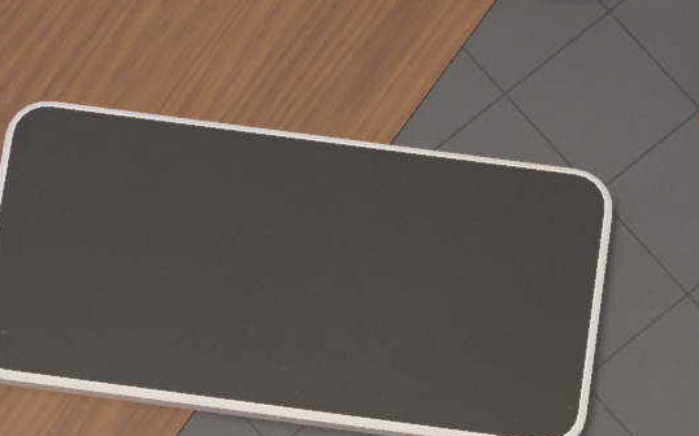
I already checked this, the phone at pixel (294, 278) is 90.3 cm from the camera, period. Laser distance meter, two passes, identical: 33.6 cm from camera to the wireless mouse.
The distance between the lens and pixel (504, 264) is 90.4 cm.
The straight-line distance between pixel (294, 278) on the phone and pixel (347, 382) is 2.5 cm.
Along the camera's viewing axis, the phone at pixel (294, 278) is 90.3 cm out.
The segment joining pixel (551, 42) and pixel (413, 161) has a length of 4.3 cm.
